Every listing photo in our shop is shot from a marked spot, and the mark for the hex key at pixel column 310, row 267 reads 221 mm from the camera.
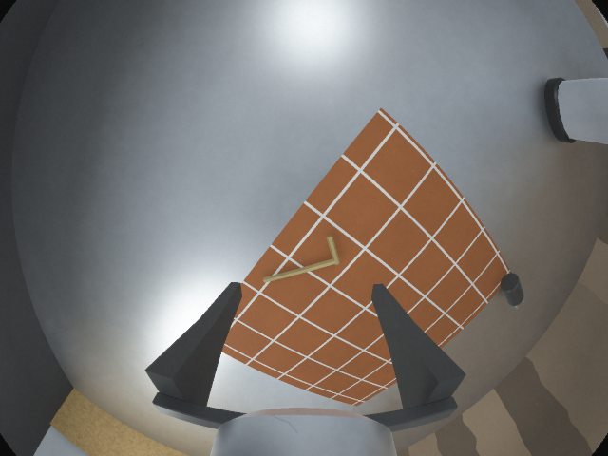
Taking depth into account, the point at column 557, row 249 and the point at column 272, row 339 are 504 mm apart.
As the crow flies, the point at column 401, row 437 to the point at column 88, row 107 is 963 mm.
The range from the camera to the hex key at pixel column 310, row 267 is 221 mm.
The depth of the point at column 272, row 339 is 261 mm.
